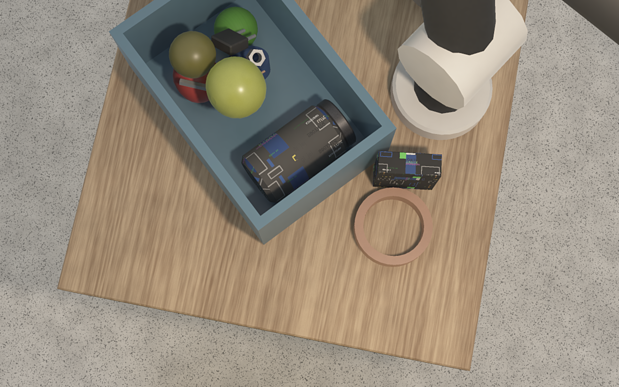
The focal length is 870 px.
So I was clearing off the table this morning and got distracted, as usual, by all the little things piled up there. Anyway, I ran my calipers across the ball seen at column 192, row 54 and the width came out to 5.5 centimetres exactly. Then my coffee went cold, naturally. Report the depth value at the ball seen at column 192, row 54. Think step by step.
Physical size ≈ 5.5 cm (from the question)
Edges: (175, 37), (209, 71)
Apparent size = √((209 - 175)² + (71 - 37)²) = 48 px
Depth = focal length · physical size / apparent size = 870 · 5.5 / 48 = 99.7 cm
